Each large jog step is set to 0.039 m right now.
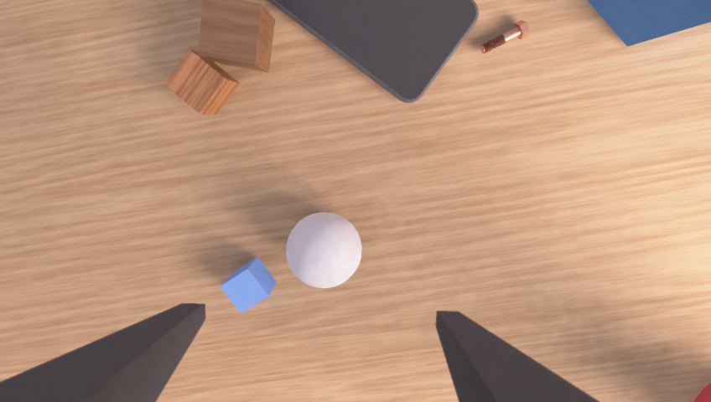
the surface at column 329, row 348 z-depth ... 0.29 m
